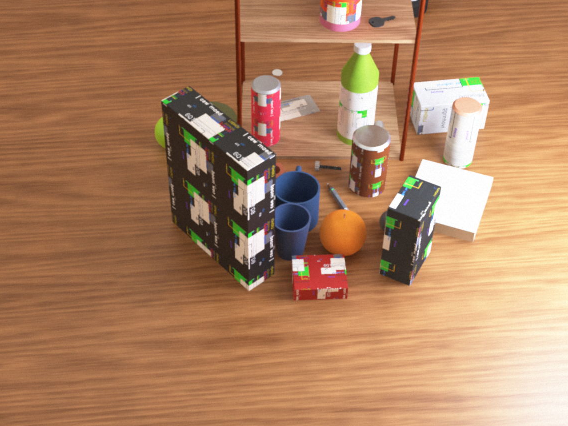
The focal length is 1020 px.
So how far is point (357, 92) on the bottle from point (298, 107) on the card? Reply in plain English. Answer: The distance is about 0.19 m.
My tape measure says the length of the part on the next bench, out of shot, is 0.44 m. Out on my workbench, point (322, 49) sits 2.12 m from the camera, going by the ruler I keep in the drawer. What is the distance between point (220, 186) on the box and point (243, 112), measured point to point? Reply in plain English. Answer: 0.43 m
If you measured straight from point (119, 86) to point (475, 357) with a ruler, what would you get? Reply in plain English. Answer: I get 0.9 m.
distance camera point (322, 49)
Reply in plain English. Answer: Based on your figure, 2.12 m.
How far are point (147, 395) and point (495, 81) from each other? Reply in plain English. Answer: Straight line: 0.98 m.
